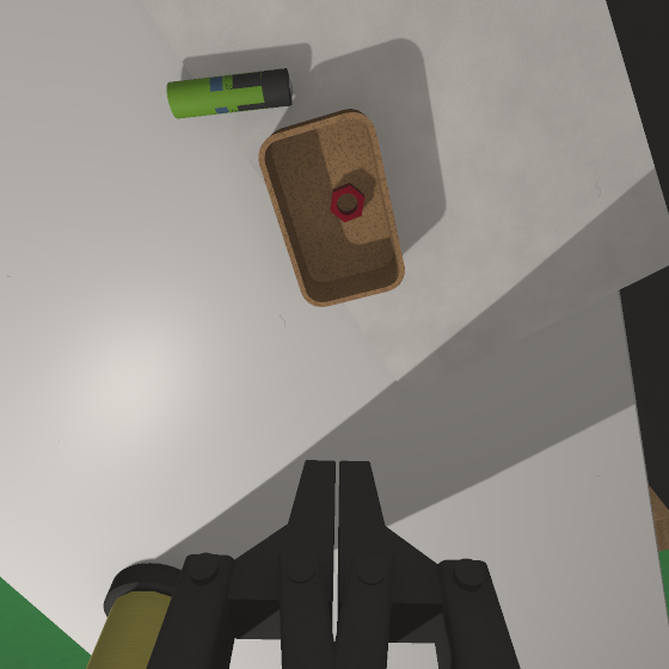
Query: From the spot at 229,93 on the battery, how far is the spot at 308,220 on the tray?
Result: I'd say 83 mm.
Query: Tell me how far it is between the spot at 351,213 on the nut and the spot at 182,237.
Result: Close to 112 mm.
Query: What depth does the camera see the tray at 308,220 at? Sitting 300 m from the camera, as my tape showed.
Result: About 300 mm, going by the photo. Is 300 m a typo?
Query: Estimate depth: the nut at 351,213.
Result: Roughly 290 mm.
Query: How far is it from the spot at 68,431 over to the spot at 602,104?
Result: Looks like 438 mm.
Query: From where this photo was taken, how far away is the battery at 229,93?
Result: About 253 mm.
